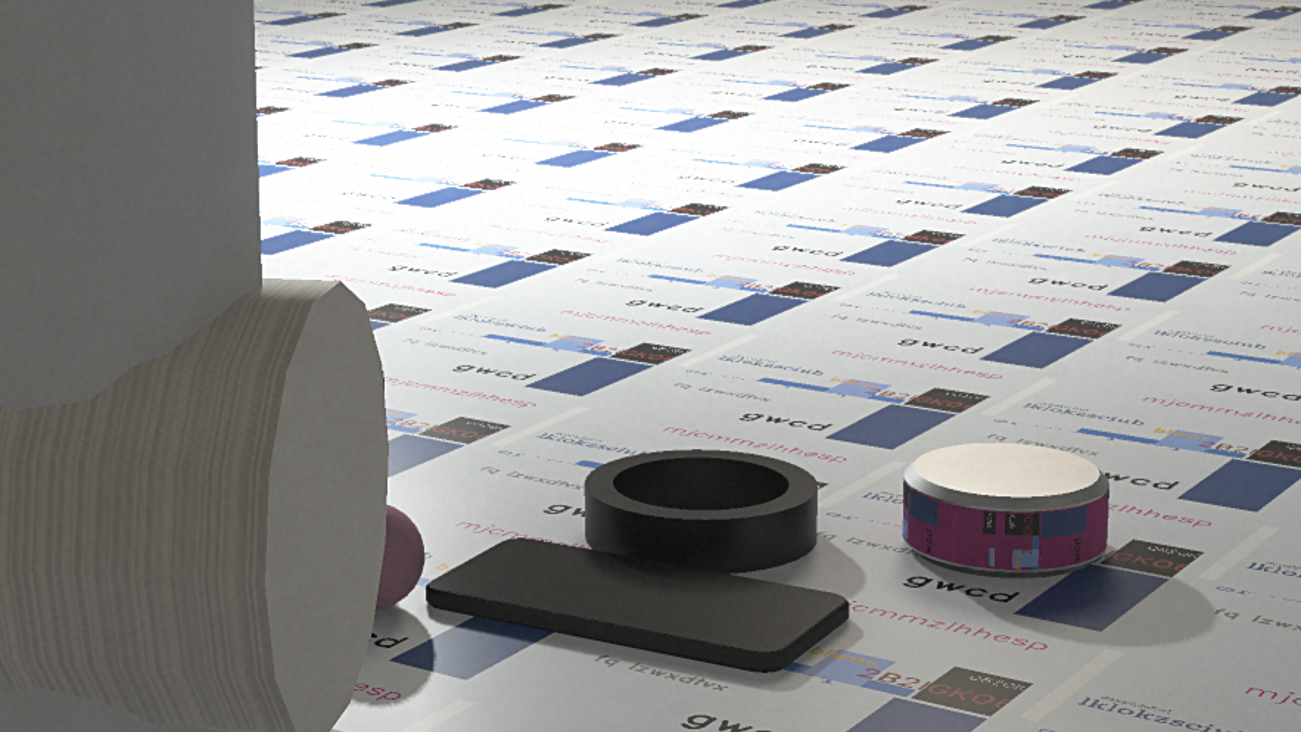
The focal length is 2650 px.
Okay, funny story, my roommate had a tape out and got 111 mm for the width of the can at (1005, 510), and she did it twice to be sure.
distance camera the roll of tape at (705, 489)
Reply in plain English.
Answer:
The roll of tape at (705, 489) is at a depth of 1590 mm.
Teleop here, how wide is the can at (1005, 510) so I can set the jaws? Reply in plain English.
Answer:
The true width of the can at (1005, 510) is 111 mm.
